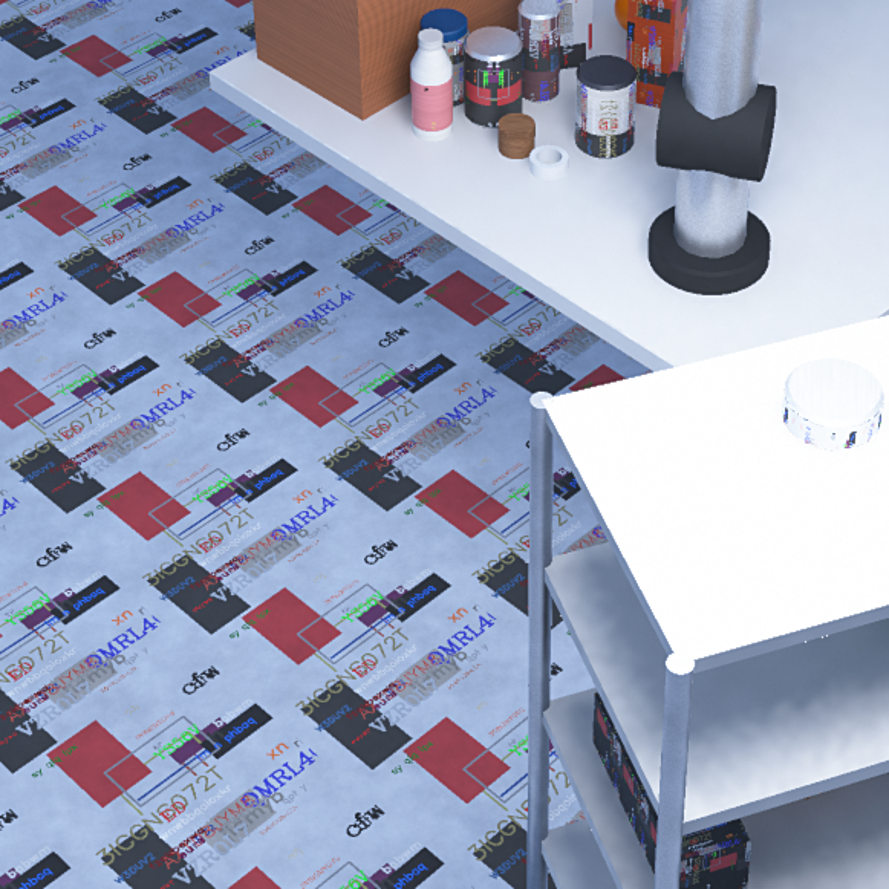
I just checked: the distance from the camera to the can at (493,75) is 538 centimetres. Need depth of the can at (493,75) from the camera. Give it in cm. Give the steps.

Distance ≈ 538.0 cm (from the question)
So the depth is 538.0 cm.
